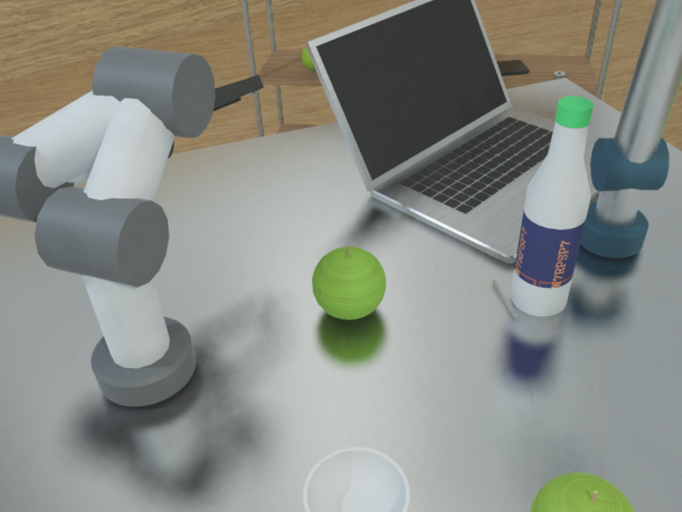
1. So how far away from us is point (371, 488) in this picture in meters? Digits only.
0.545
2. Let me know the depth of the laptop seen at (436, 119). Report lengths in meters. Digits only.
0.971
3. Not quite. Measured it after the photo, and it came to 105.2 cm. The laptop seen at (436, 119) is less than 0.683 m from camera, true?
nope
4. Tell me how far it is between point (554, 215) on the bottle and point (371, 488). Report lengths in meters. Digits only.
0.327
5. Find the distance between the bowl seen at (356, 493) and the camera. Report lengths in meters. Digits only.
0.588
